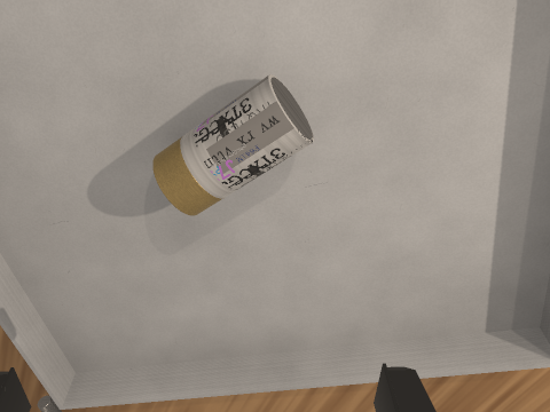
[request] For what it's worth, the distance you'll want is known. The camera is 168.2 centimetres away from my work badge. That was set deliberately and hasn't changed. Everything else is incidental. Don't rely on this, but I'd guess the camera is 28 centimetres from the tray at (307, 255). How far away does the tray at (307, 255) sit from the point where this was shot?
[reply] The distance between the lens and the tray at (307, 255) is 21 centimetres.
